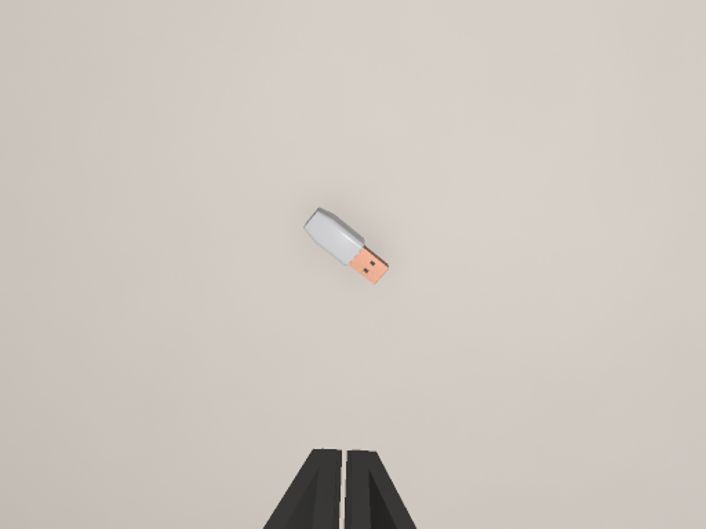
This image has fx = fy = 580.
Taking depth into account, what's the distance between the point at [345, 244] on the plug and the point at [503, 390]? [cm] 8.7cm
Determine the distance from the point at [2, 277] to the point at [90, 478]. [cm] 9.1cm
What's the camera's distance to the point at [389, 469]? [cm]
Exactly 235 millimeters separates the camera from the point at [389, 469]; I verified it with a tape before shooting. 23.5cm
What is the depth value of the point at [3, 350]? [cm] 22.3cm
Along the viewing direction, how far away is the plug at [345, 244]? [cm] 19.6cm
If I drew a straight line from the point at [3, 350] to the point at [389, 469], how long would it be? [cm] 15.9cm
